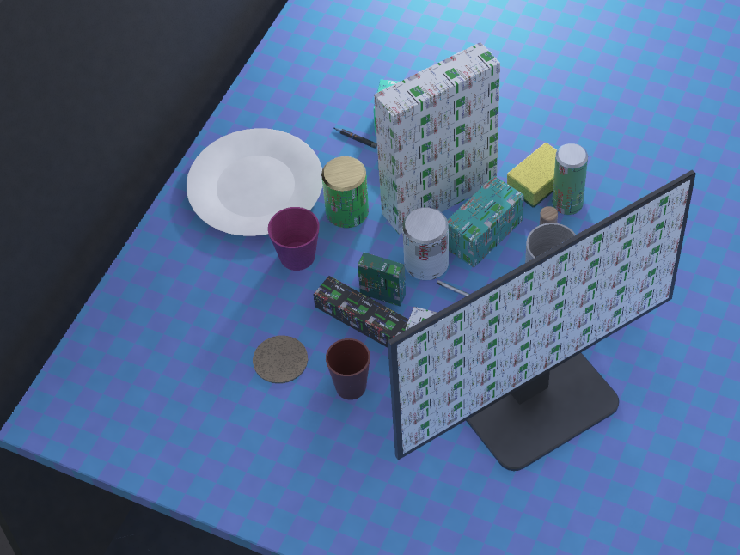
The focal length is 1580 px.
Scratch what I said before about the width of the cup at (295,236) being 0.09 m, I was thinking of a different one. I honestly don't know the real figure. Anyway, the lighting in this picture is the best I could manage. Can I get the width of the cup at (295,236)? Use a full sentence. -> The cup at (295,236) measures 0.08 m across.
